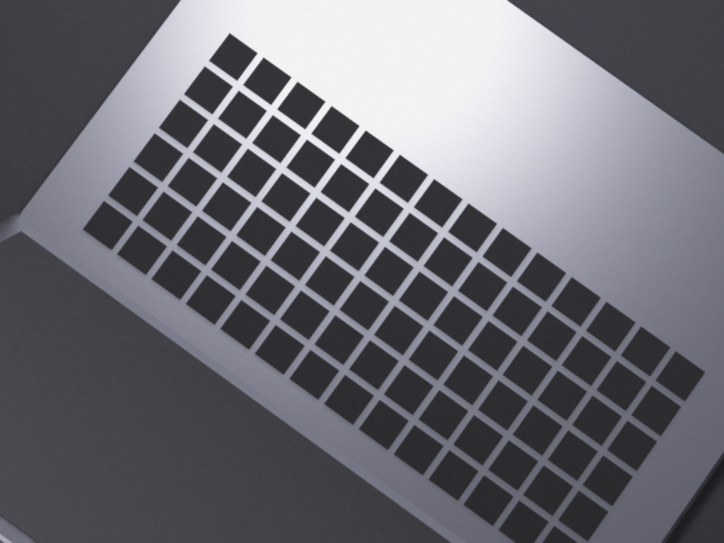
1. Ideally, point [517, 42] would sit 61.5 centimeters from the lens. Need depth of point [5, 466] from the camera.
53.2 centimeters
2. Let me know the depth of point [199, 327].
68.6 centimeters
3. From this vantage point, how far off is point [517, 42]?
70.1 centimeters
